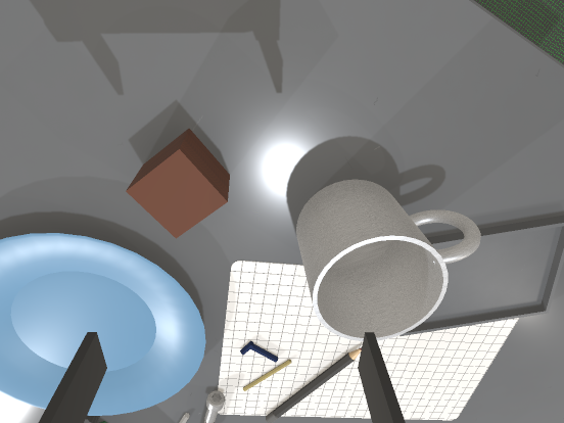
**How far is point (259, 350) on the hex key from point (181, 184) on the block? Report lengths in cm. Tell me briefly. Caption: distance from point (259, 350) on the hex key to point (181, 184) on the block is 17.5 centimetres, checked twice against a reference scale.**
17.5 centimetres, as you mentioned.

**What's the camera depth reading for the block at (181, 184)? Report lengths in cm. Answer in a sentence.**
That's 19.1 centimetres.

